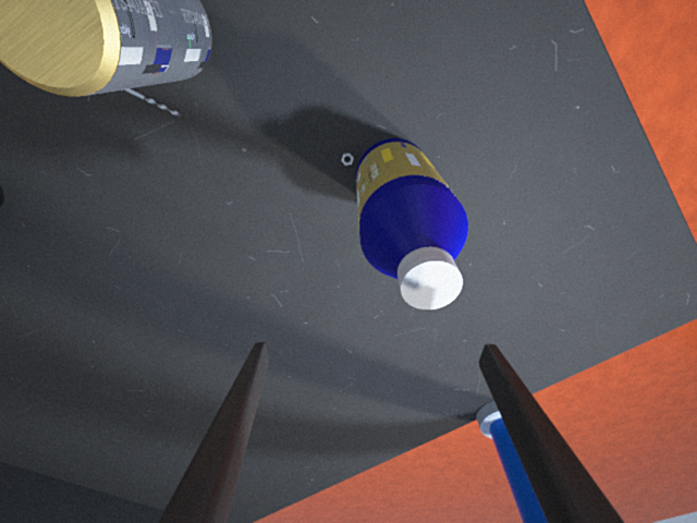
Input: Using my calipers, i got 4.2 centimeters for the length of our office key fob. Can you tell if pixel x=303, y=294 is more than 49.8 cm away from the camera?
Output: No
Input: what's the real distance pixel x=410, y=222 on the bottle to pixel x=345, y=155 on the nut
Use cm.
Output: It comes to 13.7 cm.
